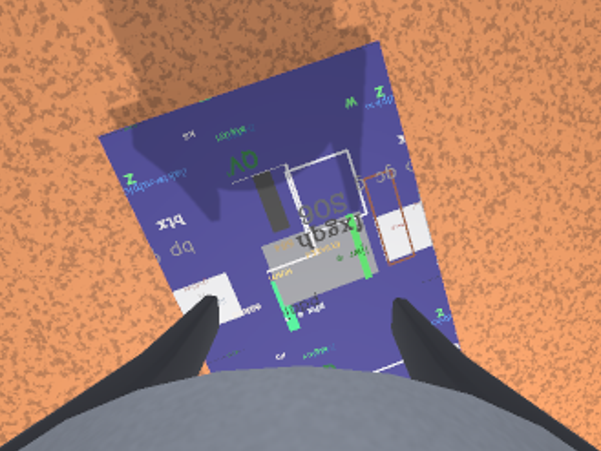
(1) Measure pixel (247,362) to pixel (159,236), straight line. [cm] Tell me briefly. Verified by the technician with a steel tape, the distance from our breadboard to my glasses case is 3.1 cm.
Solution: Straight line: 9 cm.
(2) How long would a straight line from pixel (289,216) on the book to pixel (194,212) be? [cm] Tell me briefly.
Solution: Roughly 5 cm in a straight line.
